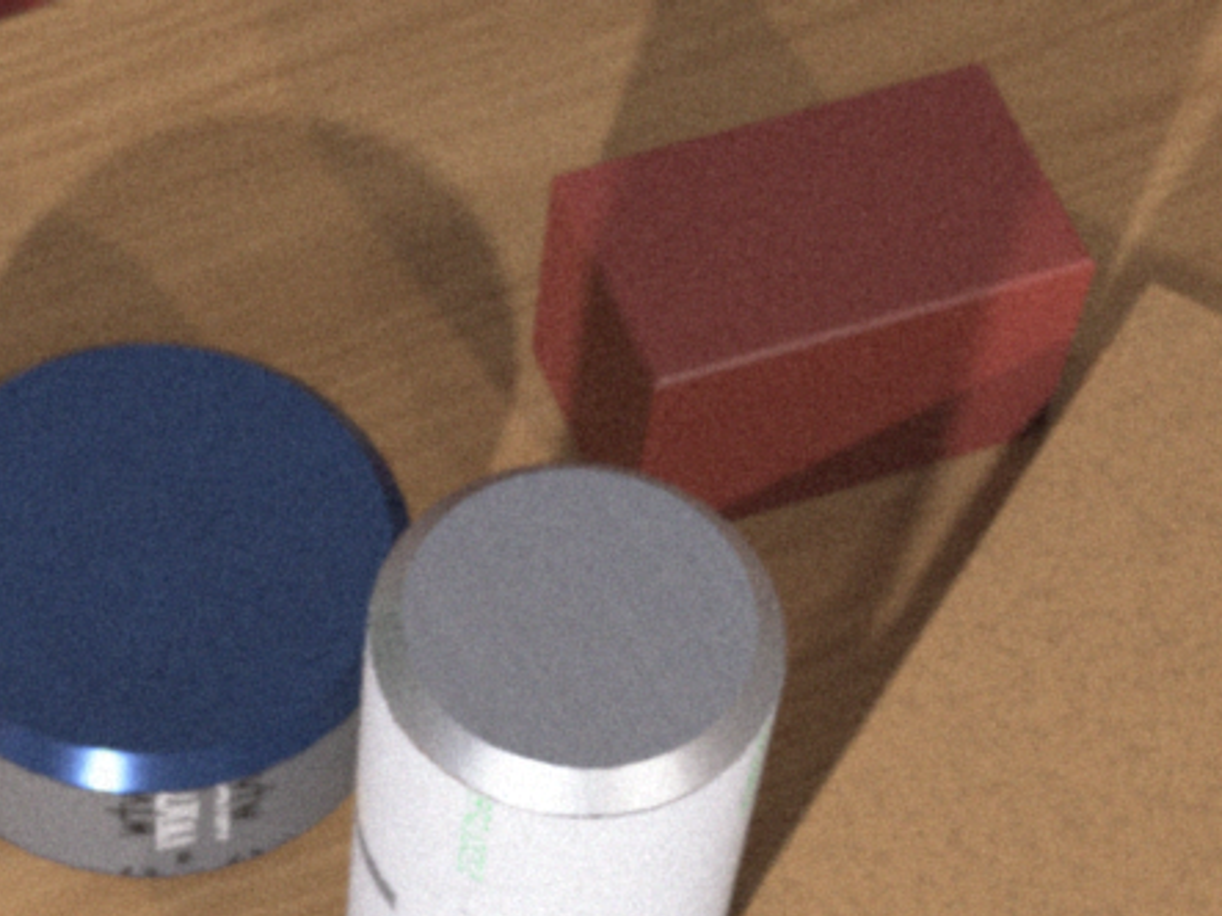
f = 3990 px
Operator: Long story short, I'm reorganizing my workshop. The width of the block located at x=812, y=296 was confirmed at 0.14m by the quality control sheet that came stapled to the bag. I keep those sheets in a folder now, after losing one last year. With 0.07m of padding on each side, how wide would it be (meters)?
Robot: 0.28m
